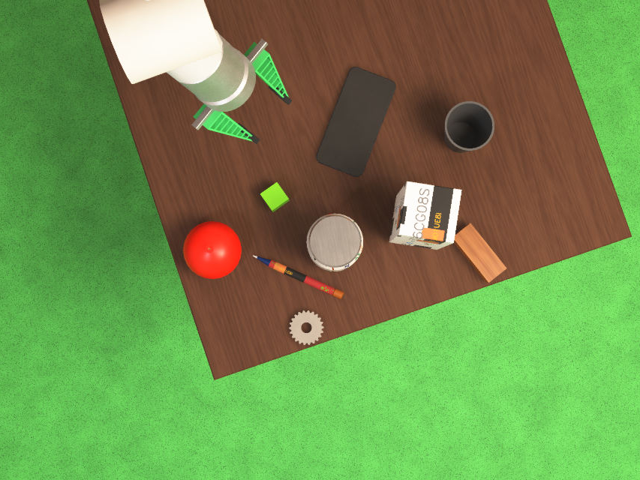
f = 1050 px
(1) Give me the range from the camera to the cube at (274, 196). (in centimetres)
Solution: 152.7 centimeters
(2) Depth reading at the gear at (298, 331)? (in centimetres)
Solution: 153.6 centimeters
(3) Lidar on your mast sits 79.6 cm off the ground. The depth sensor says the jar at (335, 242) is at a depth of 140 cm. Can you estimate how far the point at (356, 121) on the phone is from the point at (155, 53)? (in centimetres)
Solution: 54.3 centimeters
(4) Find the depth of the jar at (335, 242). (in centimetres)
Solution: 140 centimeters
